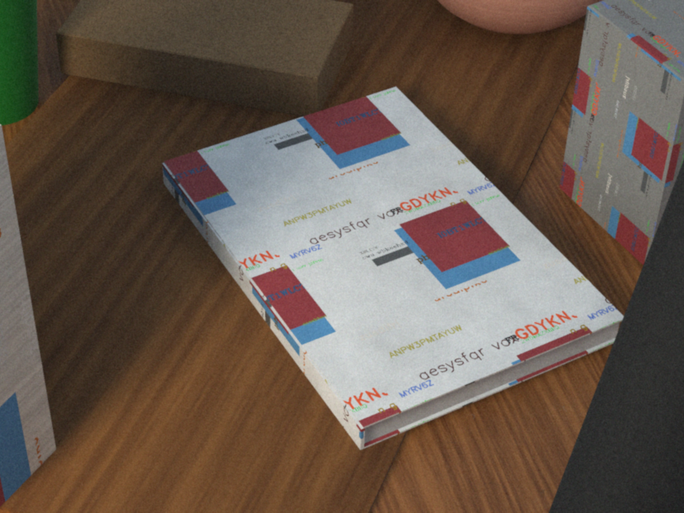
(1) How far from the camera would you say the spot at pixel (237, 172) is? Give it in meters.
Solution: 0.835 m
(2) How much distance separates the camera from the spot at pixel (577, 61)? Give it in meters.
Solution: 0.949 m
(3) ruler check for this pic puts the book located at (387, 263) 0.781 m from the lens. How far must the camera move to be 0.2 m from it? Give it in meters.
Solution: 0.581 m
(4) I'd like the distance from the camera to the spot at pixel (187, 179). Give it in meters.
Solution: 0.829 m
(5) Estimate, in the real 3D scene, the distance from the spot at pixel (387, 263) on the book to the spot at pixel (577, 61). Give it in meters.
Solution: 0.246 m
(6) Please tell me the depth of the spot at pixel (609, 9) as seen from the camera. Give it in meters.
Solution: 0.772 m
